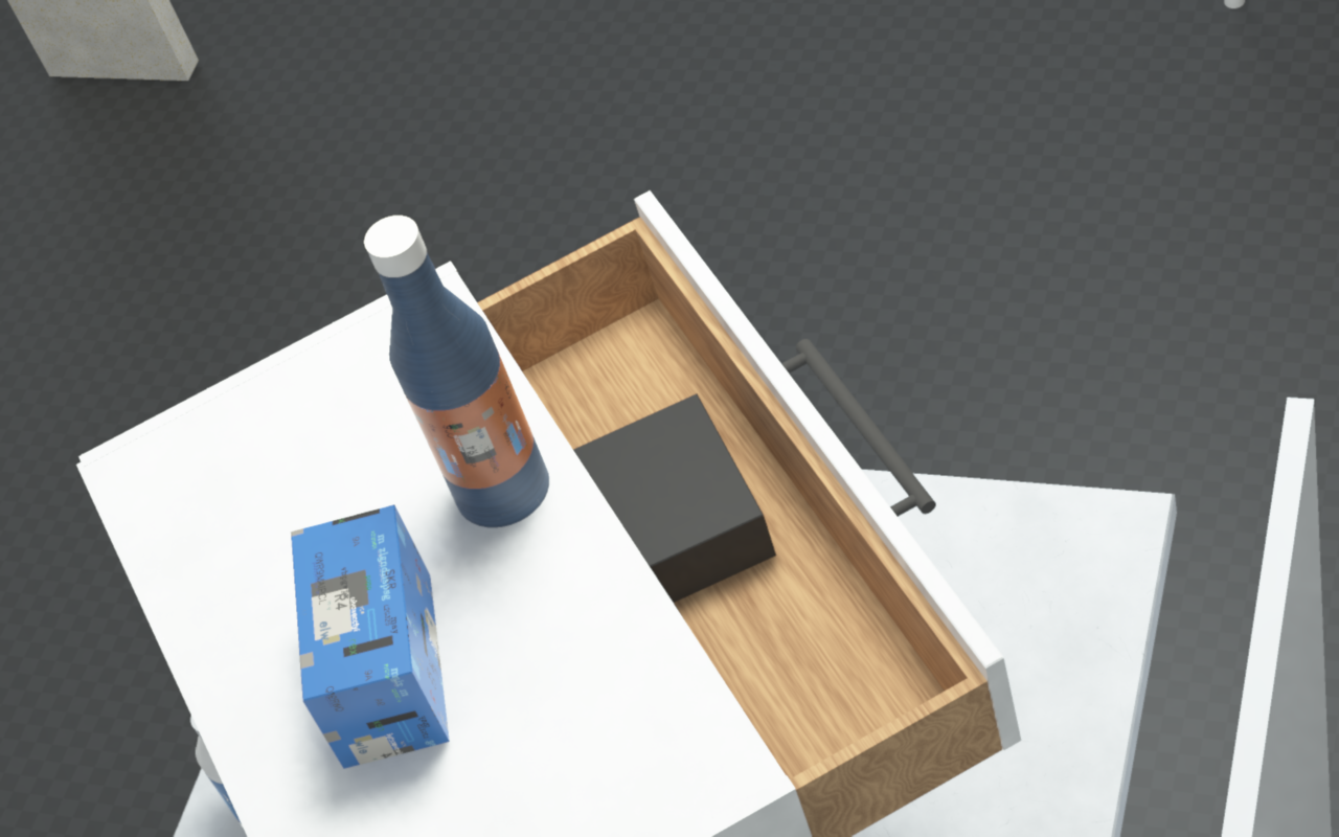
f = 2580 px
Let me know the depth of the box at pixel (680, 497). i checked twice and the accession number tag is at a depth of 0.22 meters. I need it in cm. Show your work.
True size ≈ 8.1 cm
Opposite edges: (625, 529), (737, 467)
Apparent size = √((737 − 625)² + (529 − 467)²) = 128 px
Distance = focal length × true size ÷ apparent size = 2580 × 8.1 ÷ 128 = 163.3 cm
